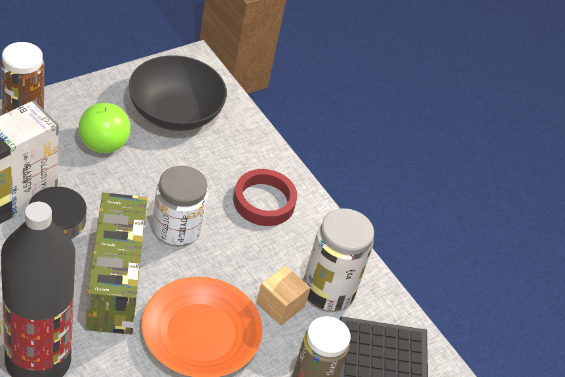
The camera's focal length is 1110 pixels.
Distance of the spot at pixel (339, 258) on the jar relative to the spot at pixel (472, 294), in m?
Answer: 1.35 metres
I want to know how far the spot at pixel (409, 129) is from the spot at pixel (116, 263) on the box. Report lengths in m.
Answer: 1.79 metres
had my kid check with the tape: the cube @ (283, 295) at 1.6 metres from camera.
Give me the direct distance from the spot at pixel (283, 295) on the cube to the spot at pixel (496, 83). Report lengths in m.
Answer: 2 metres
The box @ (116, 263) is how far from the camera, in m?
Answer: 1.54 metres
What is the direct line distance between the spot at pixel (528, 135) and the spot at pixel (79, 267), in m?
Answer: 1.97 metres
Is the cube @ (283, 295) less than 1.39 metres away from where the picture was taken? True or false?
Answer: false
